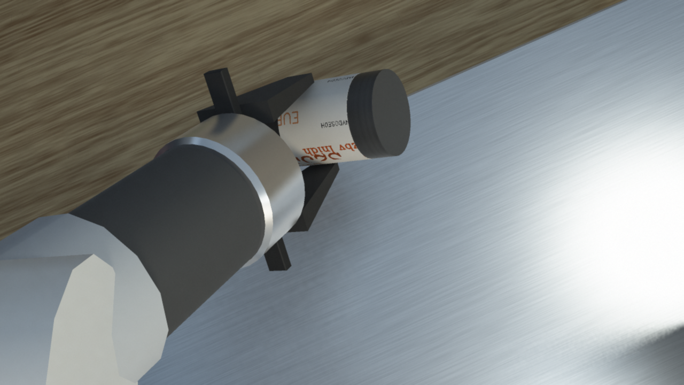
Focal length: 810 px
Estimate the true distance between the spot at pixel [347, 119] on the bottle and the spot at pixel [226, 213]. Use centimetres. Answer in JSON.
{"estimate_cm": 11.3}
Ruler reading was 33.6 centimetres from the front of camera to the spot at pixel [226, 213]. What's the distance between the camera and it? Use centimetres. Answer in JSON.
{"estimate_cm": 33.6}
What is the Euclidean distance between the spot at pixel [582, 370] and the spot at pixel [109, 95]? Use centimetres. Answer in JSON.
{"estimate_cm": 103.8}
